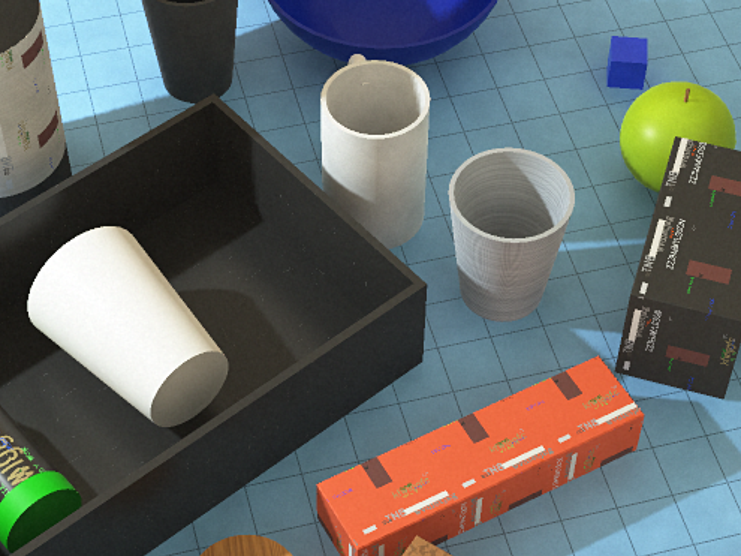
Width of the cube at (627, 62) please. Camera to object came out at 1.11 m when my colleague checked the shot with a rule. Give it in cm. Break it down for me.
Depth = 111.0 cm (from the question)
Opposite edges: (608, 61), (646, 64)
Span in the image = √((646 - 608)² + (64 - 61)²) = 38 px
Focal length ≈ 1770 px
Physical span = depth × span in the image / focal length = 111.0 × 38 / 1770 = 2.4 cm
